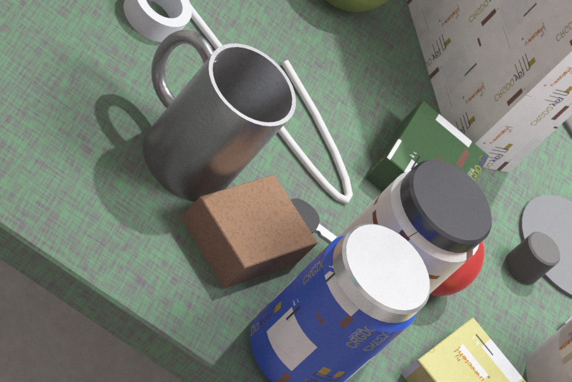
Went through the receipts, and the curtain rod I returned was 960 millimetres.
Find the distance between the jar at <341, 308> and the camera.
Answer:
1198 millimetres or so.
